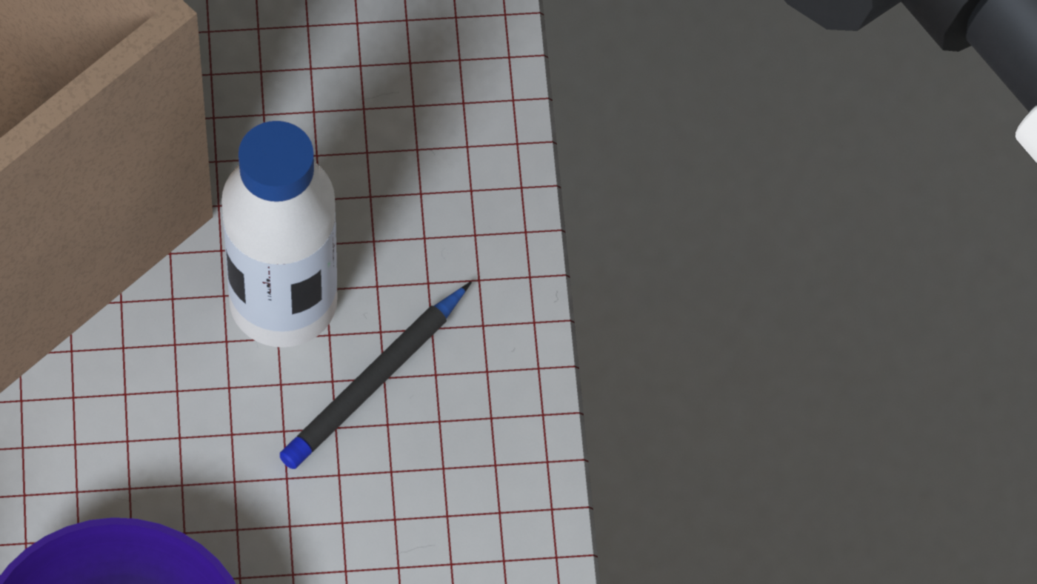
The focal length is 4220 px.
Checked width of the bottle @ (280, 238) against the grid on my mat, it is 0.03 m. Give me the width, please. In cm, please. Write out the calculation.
Physical size = 3.0 cm (your figure)
No estimate is needed, so the answer is 3.0 cm.
